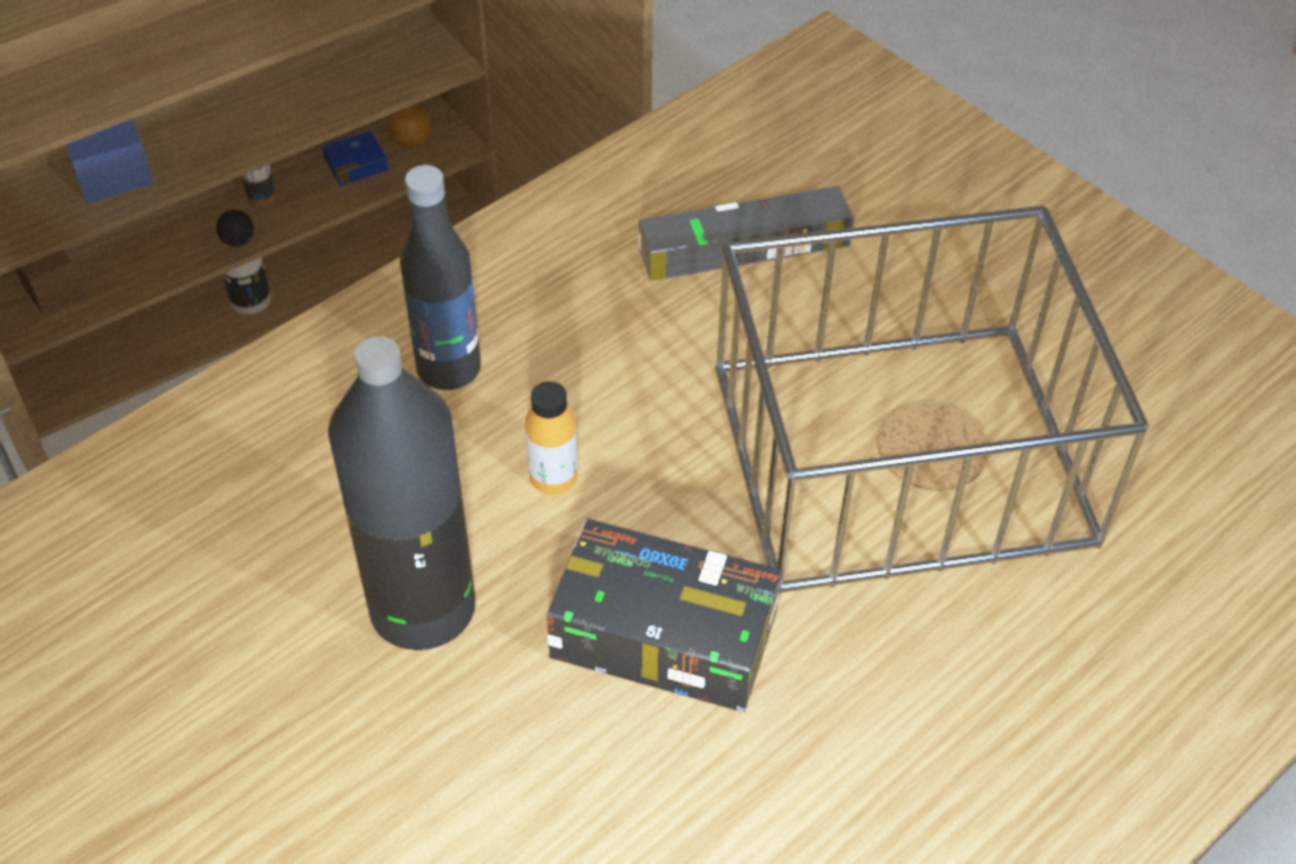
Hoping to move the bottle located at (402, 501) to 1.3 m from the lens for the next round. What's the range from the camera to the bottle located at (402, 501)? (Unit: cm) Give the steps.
True size ≈ 8.4 cm
Edges: (345, 506), (459, 480)
Size in the image = √((459 − 345)² + (506 − 480)²) = 117 px
Focal length ≈ 1660 px
Depth = focal length × true size ÷ size in the image = 1660 × 8.4 ÷ 117 = 119.2 cm
